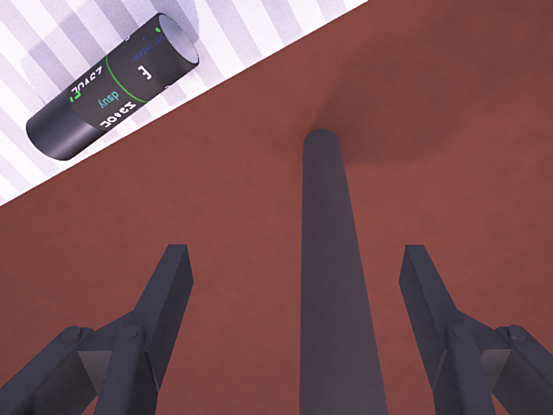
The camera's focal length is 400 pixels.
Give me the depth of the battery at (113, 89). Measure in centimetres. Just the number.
14.6

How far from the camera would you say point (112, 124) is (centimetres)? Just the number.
15.9

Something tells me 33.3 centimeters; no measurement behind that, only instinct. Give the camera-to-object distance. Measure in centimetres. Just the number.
15.9

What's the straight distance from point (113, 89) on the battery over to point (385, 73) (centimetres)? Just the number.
79.5

